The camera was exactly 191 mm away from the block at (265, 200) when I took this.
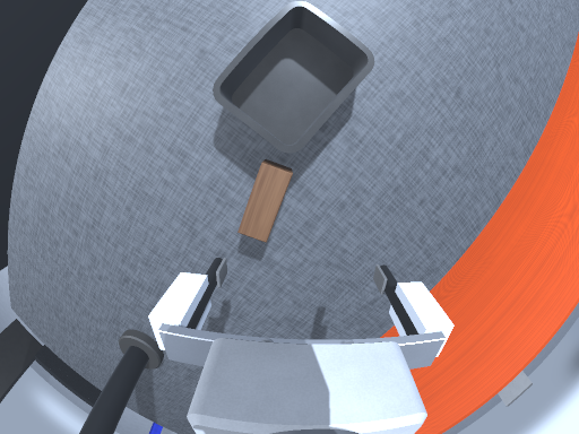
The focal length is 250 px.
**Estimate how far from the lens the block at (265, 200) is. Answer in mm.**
191 mm

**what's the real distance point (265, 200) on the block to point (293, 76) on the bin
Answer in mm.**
roughly 111 mm

